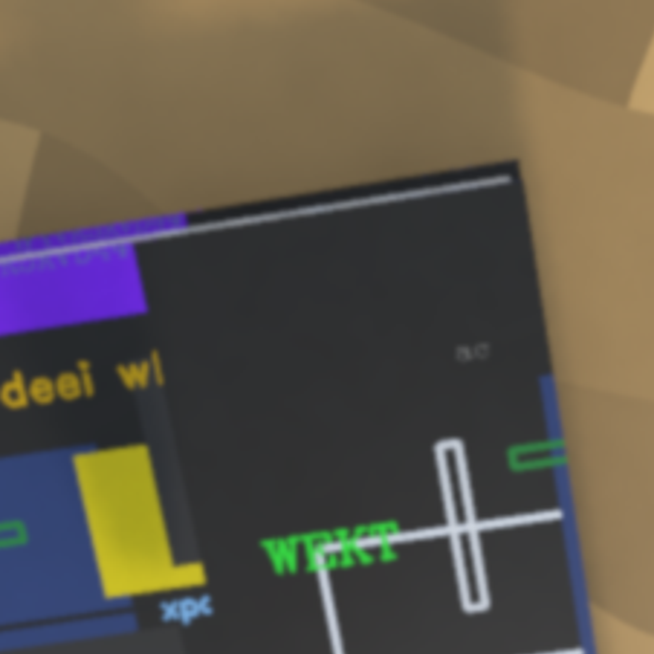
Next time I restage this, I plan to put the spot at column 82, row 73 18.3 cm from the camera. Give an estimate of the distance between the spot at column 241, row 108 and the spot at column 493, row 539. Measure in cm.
The vector from the spot at column 241, row 108 to the spot at column 493, row 539 has a length of 6.4 cm.

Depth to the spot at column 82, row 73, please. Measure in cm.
The range from the camera to the spot at column 82, row 73 is 16.4 cm.

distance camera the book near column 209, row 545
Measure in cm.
The distance between the lens and the book near column 209, row 545 is 14.9 cm.

